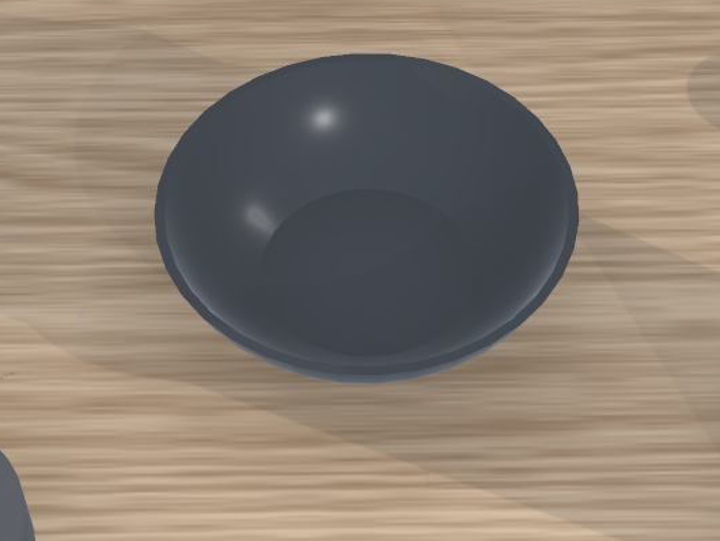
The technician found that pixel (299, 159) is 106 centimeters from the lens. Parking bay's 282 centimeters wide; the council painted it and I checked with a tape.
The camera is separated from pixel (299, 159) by 106 centimeters.
